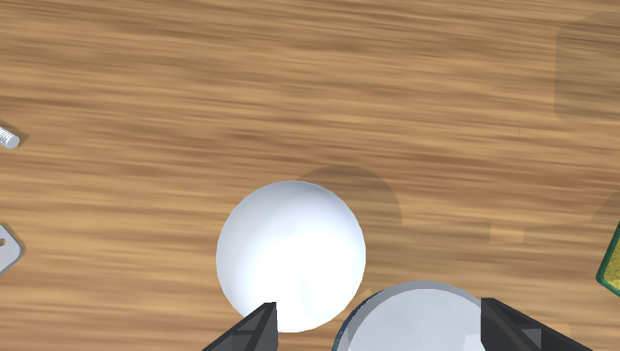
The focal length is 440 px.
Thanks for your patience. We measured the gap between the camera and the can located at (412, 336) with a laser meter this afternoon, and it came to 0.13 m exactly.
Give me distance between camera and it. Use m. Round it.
0.13

